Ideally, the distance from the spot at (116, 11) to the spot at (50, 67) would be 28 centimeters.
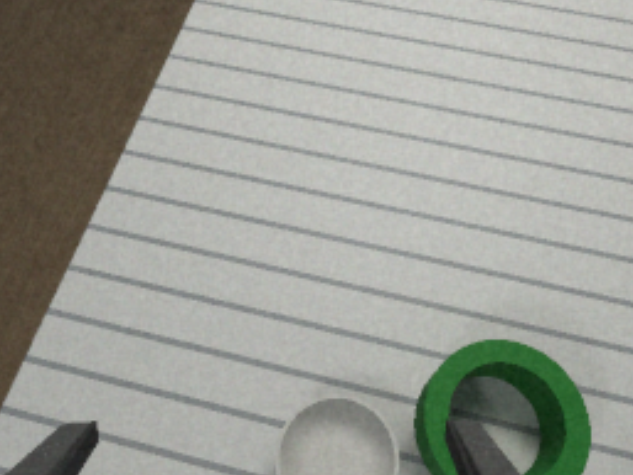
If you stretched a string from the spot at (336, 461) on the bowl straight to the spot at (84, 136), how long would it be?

137.5 centimeters

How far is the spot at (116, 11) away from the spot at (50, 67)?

27.3 centimeters

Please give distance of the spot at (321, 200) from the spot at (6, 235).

120.4 centimeters

